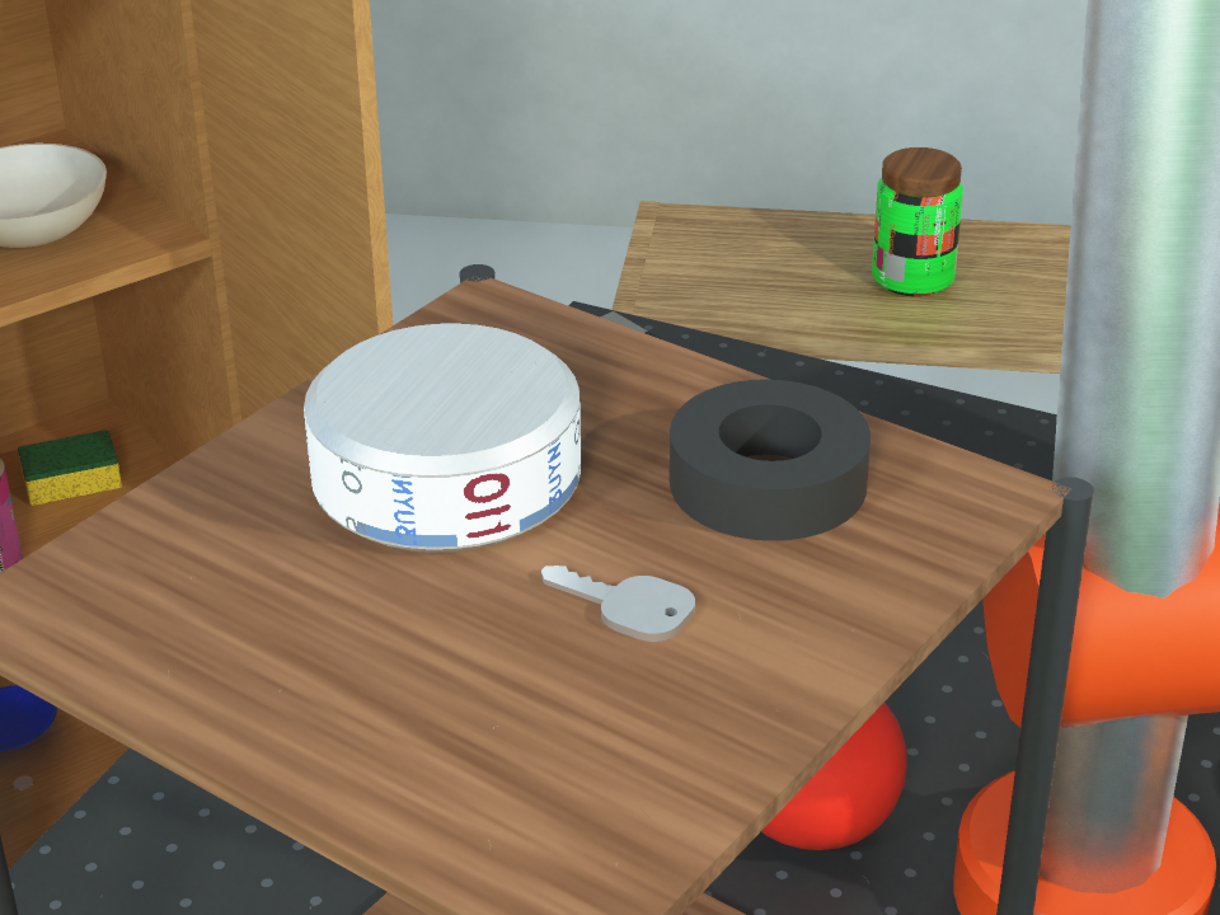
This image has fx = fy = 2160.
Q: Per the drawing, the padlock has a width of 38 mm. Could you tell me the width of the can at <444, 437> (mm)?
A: 82 mm
